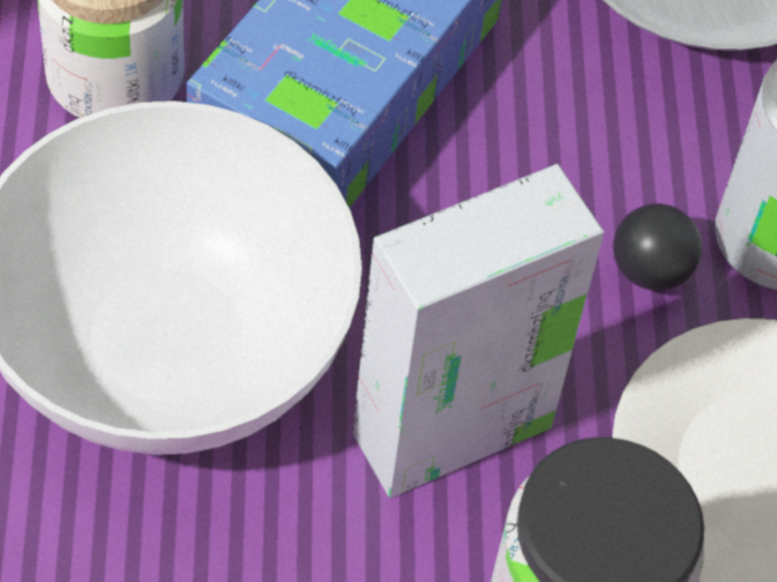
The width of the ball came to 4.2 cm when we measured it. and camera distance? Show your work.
True size ≈ 4.2 cm (your figure)
Opposite edges: (613, 247), (701, 247)
Size in the image = 701 − 613 = 88 px
Focal length ≈ 2160 px
Distance = focal length × true size ÷ size in the image = 2160 × 4.2 ÷ 88 = 103.1 cm
